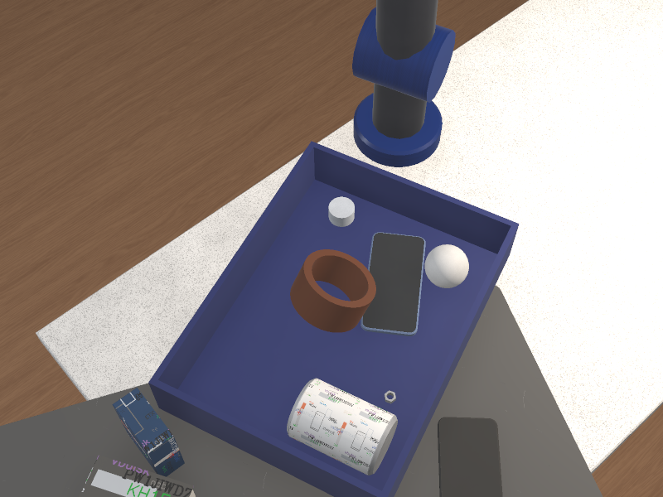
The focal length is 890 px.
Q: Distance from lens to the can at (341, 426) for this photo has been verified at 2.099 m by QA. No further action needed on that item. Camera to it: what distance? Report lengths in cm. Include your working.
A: Distance ≈ 209.9 cm (given)
No estimate is needed, so the answer is 209.9 cm.
